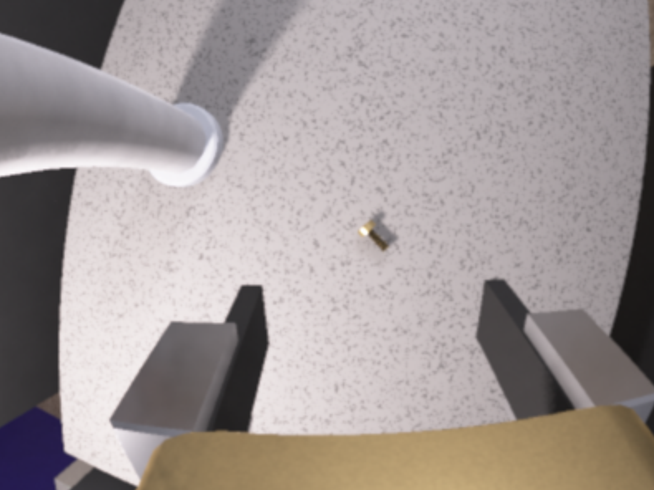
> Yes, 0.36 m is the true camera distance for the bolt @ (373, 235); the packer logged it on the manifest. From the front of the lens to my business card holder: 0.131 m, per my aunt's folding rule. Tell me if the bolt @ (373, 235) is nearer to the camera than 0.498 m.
yes
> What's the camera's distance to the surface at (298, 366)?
0.387 m from the camera.
